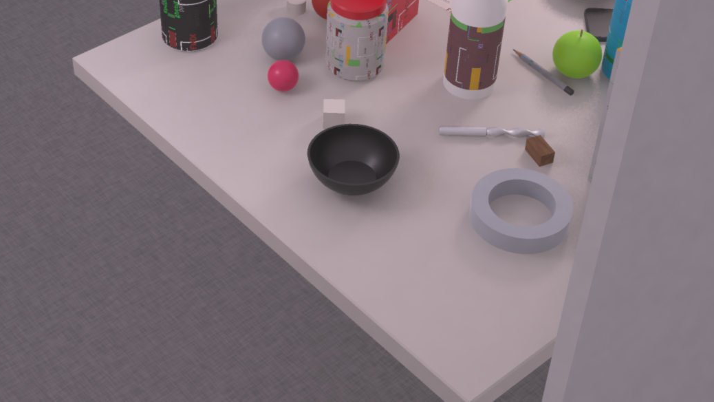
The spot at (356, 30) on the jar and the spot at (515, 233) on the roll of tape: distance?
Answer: 0.34 m
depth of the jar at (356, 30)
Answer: Looks like 1.55 m.
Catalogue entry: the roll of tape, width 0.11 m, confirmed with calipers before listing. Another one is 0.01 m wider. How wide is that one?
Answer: That would be 0.12 m.
